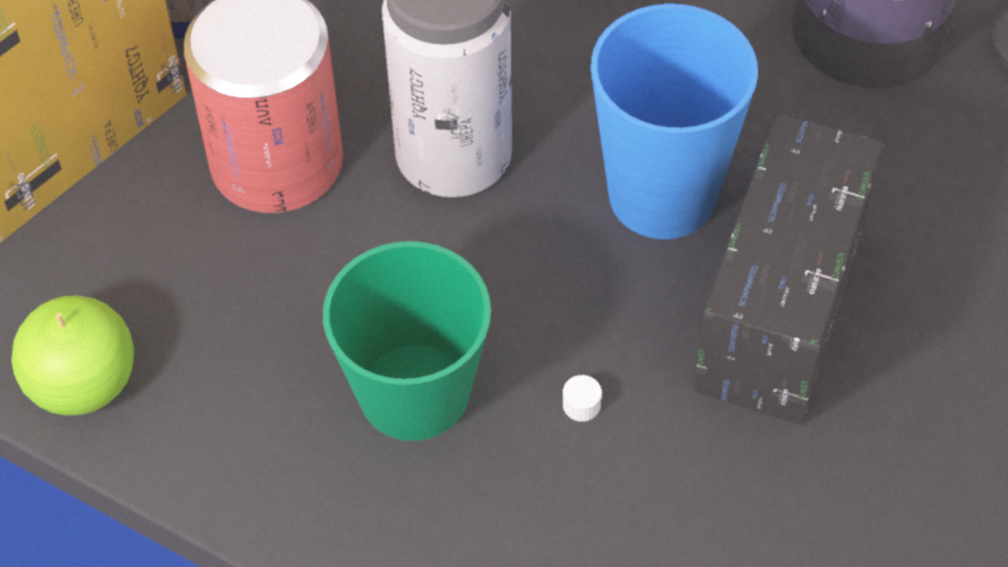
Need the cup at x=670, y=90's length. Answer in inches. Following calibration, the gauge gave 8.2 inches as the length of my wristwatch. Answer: 4.9 inches.
